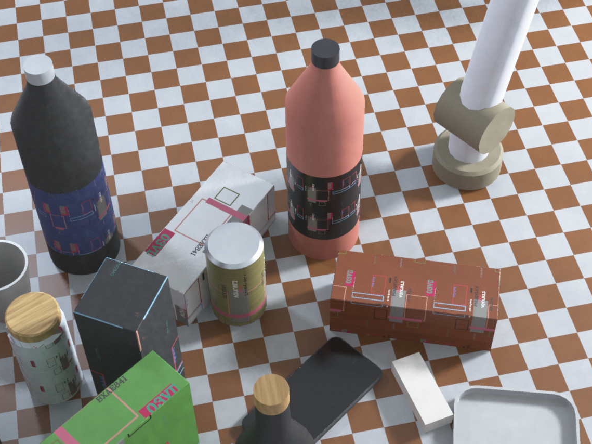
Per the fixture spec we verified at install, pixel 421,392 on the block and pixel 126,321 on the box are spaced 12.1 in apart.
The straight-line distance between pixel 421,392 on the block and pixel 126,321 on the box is 12.1 in.
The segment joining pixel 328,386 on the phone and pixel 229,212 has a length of 8.2 in.
